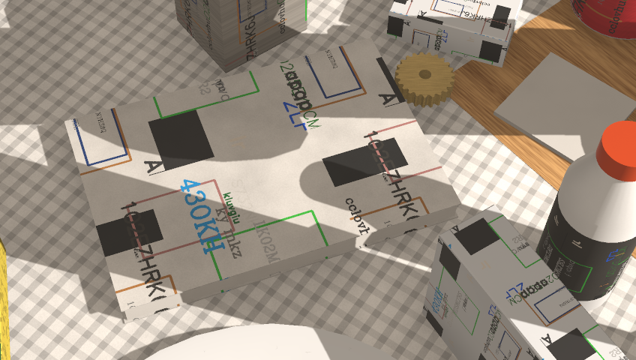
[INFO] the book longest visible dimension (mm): 222
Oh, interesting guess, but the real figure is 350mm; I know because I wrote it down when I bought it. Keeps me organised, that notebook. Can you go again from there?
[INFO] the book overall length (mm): 350
